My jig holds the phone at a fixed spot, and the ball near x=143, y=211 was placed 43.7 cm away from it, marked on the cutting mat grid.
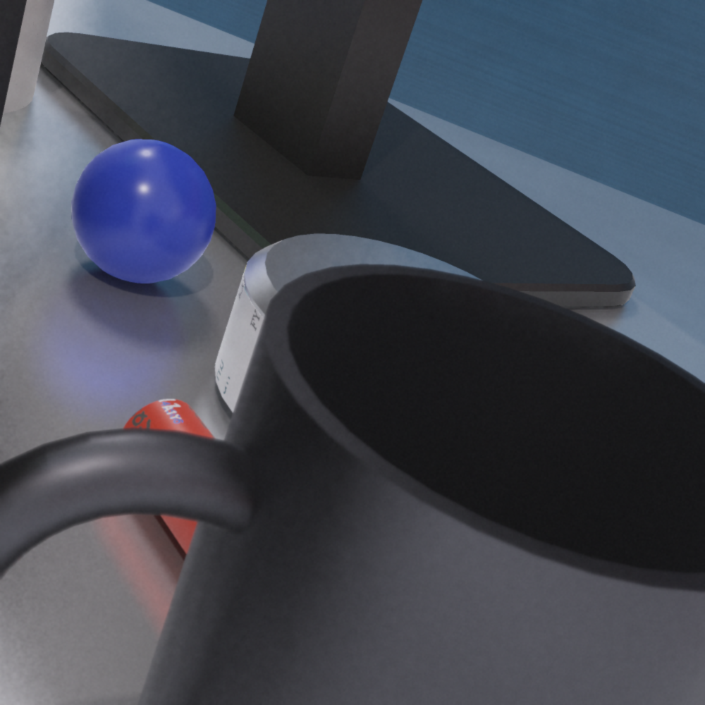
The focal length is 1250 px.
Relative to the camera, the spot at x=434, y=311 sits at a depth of 24.8 cm.
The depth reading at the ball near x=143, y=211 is 43.7 cm.
